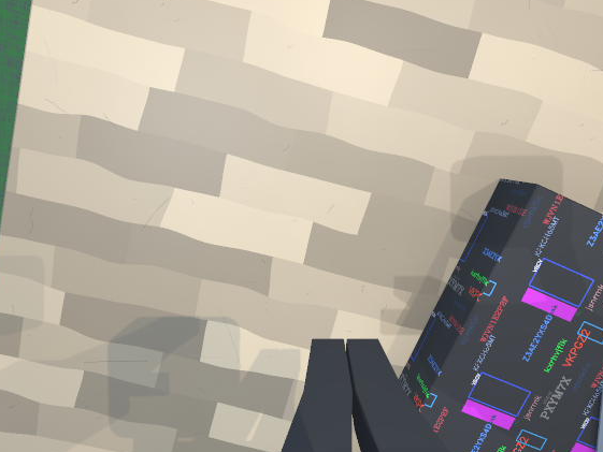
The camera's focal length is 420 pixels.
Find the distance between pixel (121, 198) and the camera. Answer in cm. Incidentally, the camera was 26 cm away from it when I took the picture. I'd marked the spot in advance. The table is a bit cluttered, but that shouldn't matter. 26 cm
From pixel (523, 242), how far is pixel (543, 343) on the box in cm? 6 cm
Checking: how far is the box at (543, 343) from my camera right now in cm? 23 cm
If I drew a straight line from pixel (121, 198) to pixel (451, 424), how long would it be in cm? 23 cm
